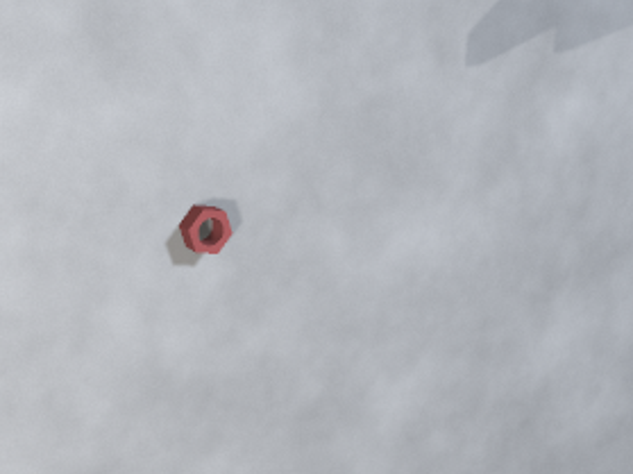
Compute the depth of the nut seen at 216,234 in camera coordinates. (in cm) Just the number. 40.7
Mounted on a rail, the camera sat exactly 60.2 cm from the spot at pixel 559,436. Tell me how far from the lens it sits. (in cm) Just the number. 60.2
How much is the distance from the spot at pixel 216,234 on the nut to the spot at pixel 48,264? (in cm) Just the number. 7.9
